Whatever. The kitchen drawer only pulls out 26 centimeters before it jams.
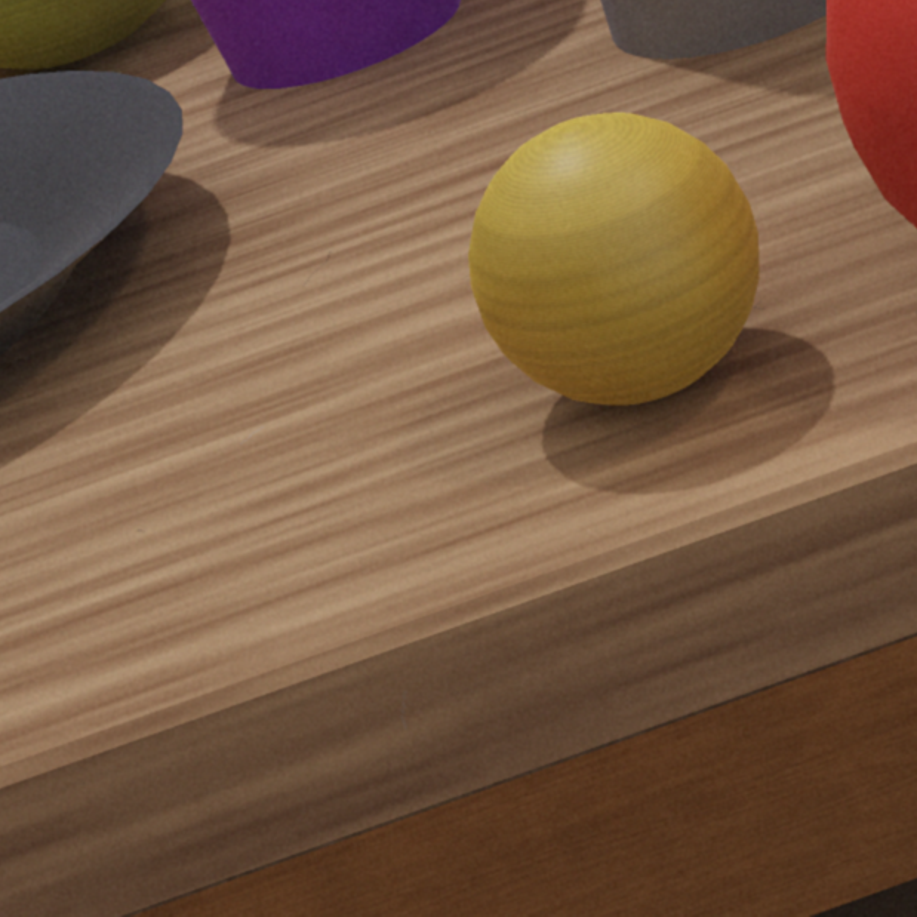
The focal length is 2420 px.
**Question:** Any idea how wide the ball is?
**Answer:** 4.1 centimeters.

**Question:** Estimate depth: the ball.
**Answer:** 33.4 centimeters.

